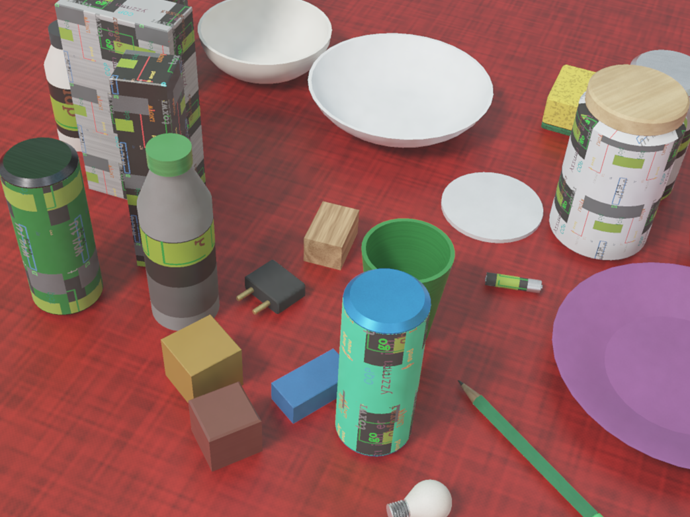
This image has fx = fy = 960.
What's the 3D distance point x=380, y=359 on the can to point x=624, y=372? Close to 22.9 cm.
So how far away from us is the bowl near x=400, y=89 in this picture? Approximately 95.4 cm.
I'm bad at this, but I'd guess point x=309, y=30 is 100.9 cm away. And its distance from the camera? Roughly 99.1 cm.
